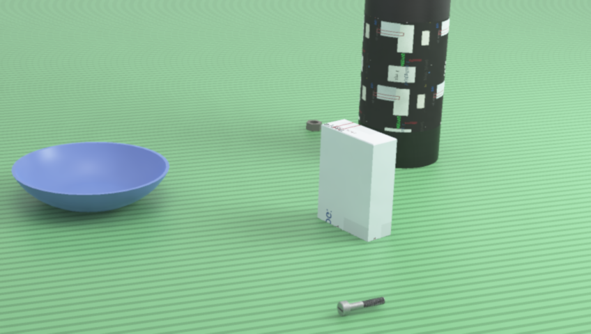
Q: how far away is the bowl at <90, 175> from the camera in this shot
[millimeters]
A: Roughly 1115 mm from the viewpoint.
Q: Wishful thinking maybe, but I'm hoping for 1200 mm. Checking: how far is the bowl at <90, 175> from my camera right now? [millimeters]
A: It's about 1115 mm away.
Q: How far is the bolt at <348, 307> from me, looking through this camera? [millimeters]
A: 860 mm or so.
